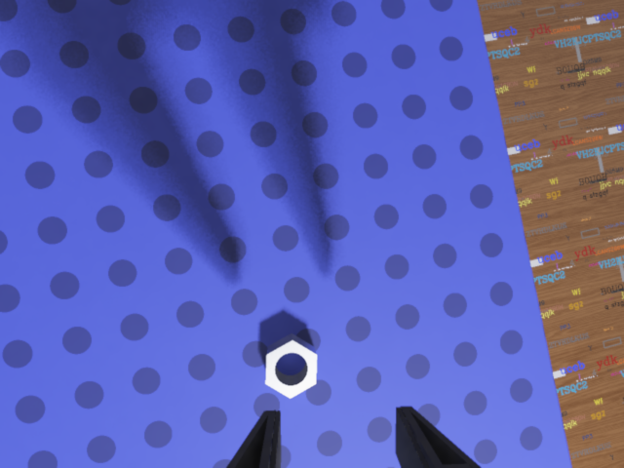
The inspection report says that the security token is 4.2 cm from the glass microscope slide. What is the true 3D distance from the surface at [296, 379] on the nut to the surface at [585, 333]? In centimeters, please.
About 133 cm.
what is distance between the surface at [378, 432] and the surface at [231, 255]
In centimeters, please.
About 9.7 cm.
